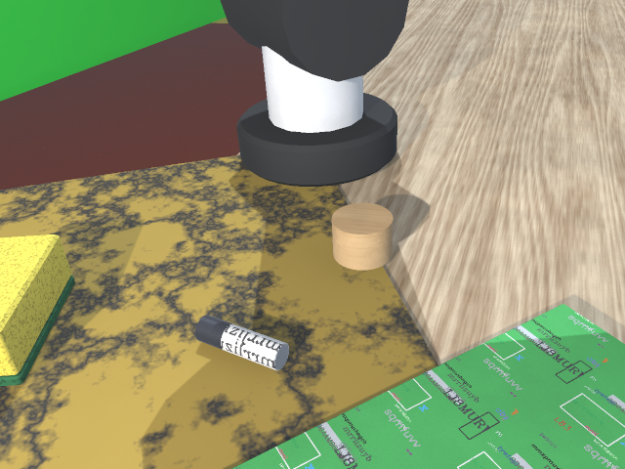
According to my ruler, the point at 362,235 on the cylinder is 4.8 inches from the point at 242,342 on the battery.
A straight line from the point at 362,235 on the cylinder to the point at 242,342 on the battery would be 4.8 inches long.
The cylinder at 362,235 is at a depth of 16.7 inches.
